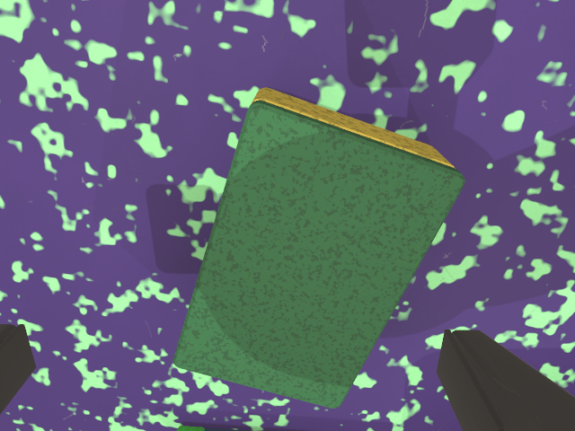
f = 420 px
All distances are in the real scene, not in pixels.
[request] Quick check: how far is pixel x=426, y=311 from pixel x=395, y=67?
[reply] Somewhere around 9.5 cm.
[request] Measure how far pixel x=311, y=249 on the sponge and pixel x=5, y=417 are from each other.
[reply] Around 18.3 cm, point to point.
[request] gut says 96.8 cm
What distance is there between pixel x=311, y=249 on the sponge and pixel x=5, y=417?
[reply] approx 18.3 cm
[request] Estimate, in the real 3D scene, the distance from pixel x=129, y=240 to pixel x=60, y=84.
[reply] roughly 5.8 cm
